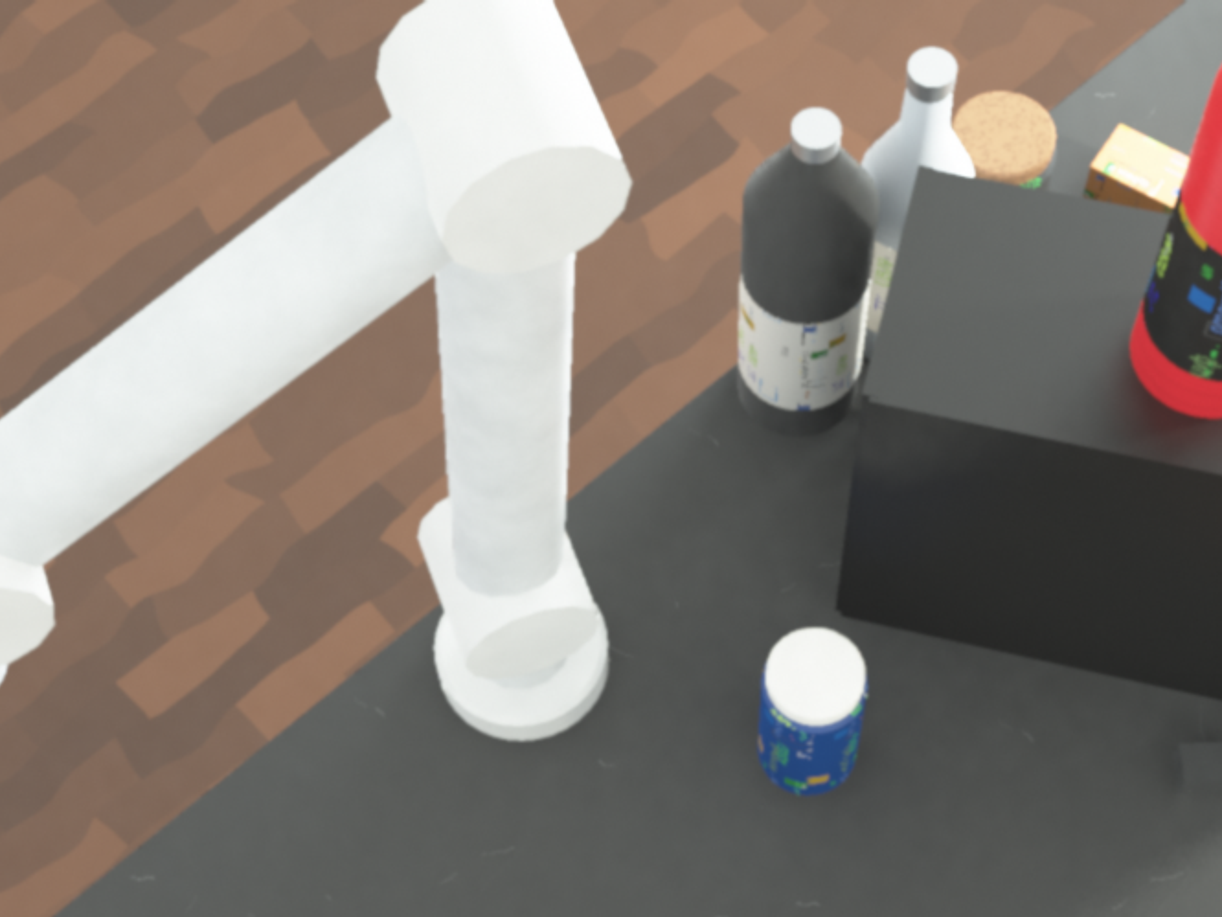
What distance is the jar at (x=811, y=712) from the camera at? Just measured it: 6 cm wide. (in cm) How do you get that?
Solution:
Actual size ≈ 6.0 cm (from the question)
Edges: (762, 709), (862, 714)
Size in pixels = √((862 - 762)² + (714 - 709)²) = 100 px
Focal length ≈ 2230 px
Distance from the camera = focal length × actual size / size in pixels = 2230 × 6.0 / 100 = 133.8 cm
